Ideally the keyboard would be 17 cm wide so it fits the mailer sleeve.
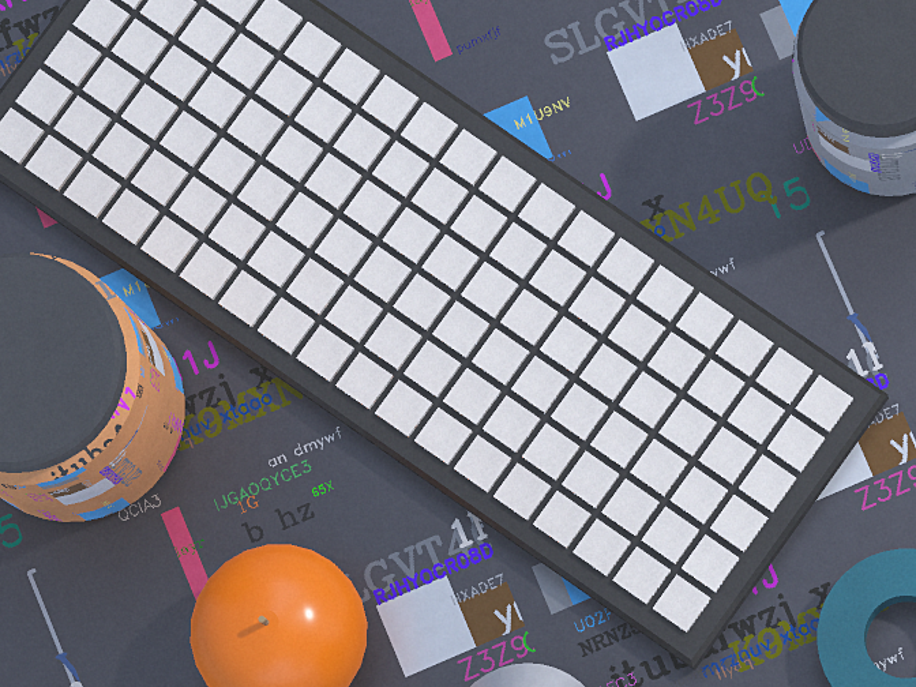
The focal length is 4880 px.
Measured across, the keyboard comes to 13 cm.
